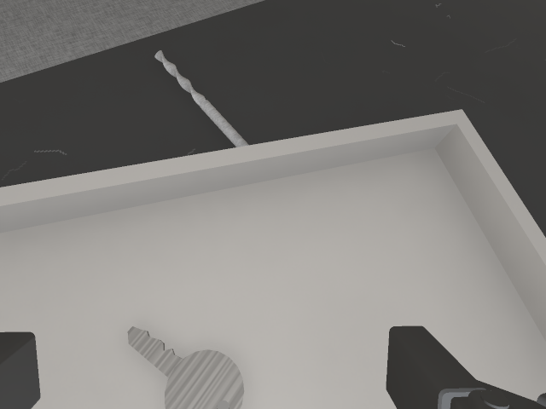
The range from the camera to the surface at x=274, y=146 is 0.137 metres.
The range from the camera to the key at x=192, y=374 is 0.112 metres.
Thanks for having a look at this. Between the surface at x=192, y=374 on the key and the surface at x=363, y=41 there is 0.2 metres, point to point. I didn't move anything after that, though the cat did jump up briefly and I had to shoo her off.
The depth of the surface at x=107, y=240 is 0.133 metres.
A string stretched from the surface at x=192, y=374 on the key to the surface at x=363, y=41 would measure 0.2 metres.
